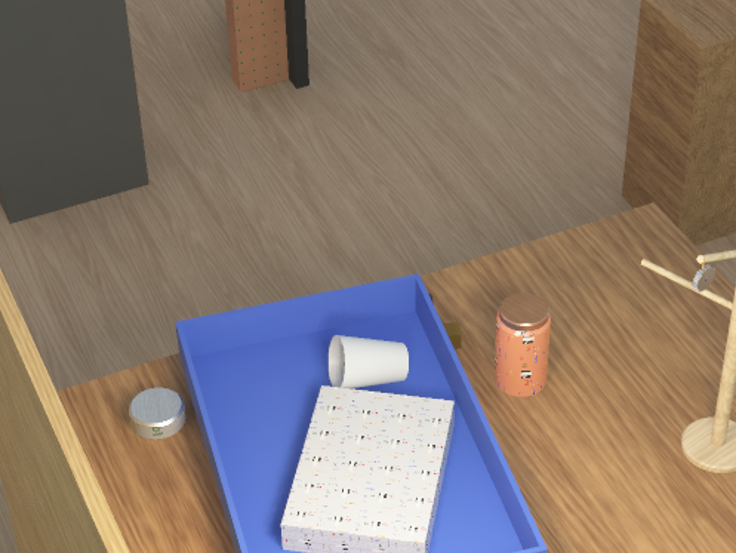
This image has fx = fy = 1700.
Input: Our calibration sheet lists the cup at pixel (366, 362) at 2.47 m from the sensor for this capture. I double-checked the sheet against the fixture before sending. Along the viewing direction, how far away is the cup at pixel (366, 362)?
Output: 2.47 m
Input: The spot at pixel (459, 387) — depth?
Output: 2.49 m
